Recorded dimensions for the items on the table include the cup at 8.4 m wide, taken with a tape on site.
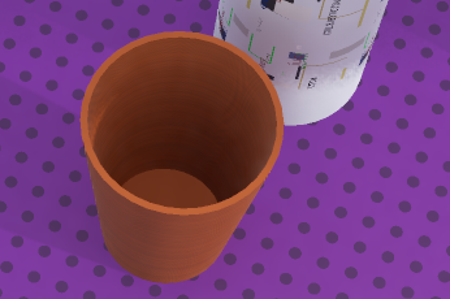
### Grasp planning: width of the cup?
About 8.4 centimetres, going by the photo. Is 8.4 m a typo?

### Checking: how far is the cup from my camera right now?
93.2 centimetres.

